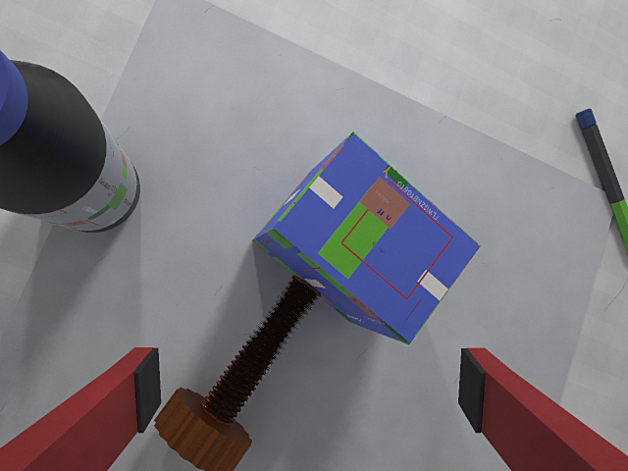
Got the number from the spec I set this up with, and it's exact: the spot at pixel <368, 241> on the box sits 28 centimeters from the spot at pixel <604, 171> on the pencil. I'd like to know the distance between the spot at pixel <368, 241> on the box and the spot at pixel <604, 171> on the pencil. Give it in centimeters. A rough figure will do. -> 28 centimeters
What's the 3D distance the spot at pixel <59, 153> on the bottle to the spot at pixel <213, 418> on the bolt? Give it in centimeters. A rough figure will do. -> 19 centimeters
